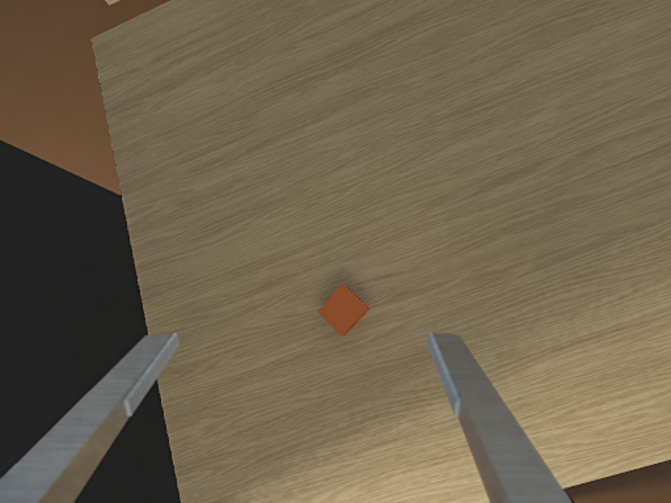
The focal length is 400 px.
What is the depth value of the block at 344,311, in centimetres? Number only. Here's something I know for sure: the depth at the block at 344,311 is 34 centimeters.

34

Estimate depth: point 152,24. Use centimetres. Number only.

47.3

